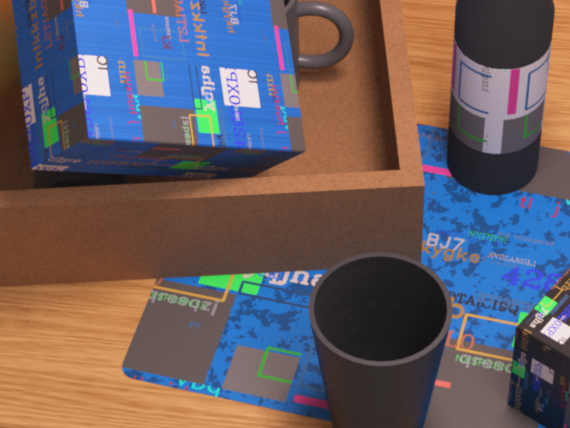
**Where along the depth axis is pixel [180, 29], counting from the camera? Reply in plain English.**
Relative to the camera, pixel [180, 29] sits at a depth of 1.167 m.

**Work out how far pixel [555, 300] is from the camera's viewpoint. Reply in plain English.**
Pixel [555, 300] has a depth from the camera of 1.134 m.

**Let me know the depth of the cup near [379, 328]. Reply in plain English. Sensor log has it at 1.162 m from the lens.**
Relative to the camera, the cup near [379, 328] sits at a depth of 1.162 m.

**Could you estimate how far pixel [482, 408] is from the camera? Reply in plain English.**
Measured from the camera, pixel [482, 408] is 1.179 m away.

